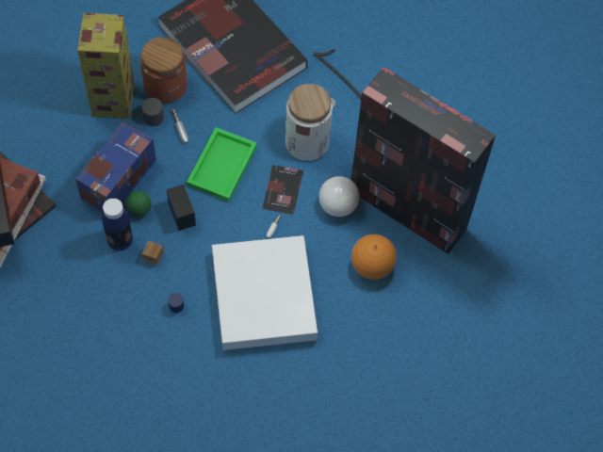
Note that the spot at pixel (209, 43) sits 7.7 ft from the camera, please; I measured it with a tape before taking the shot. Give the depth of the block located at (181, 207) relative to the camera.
7.1 ft
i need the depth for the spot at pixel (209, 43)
7.7 ft
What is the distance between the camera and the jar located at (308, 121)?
7.1 ft
